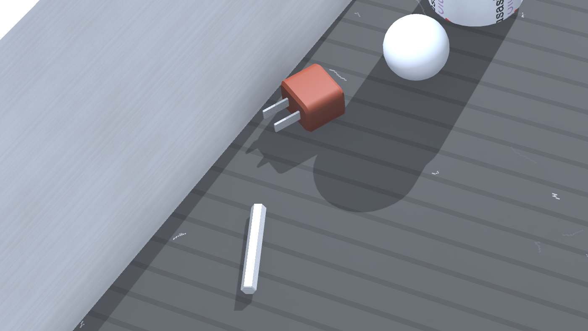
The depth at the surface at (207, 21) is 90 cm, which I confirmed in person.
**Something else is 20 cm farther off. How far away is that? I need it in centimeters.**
110

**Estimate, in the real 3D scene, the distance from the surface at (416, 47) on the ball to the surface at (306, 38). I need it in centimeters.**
7.7

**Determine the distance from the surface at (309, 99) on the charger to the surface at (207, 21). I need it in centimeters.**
9.6

